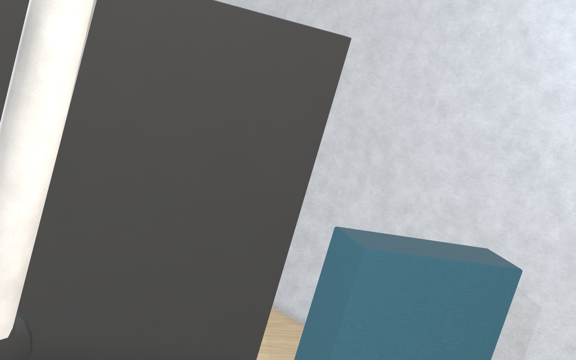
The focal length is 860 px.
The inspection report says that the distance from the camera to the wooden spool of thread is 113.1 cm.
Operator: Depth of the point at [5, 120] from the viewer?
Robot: About 57.2 cm
